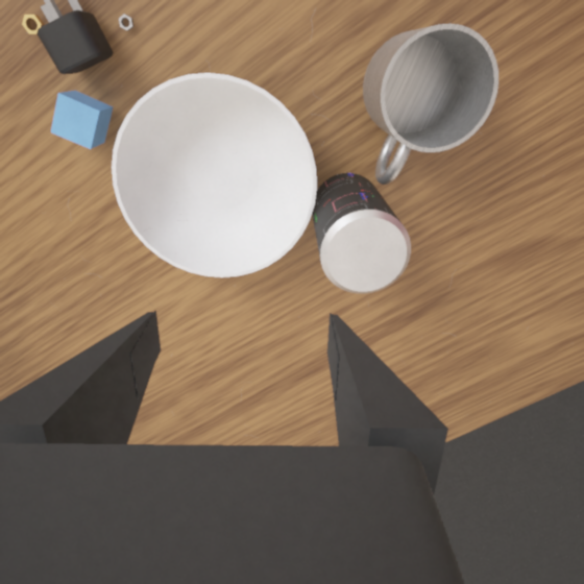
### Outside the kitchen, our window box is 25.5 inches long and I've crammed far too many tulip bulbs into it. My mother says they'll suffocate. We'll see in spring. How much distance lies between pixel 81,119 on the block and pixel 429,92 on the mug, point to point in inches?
11.4 inches.

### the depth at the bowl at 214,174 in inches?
16 inches.

